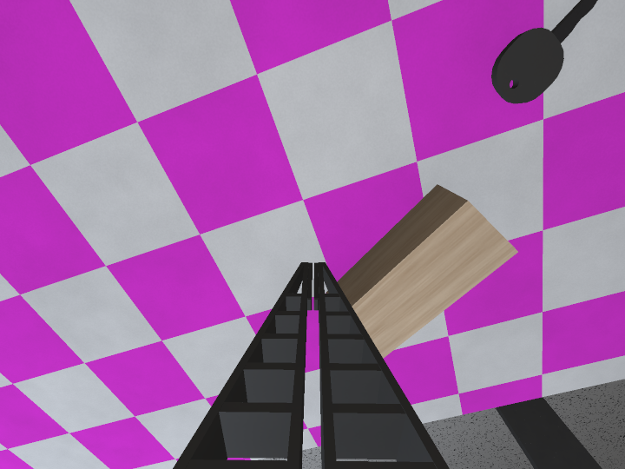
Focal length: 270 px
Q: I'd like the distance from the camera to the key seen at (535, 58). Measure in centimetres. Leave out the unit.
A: 11.5
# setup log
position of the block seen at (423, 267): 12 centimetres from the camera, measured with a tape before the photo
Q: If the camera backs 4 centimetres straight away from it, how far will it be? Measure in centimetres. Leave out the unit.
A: 16
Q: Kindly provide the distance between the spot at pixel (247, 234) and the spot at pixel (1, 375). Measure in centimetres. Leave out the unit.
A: 20.2
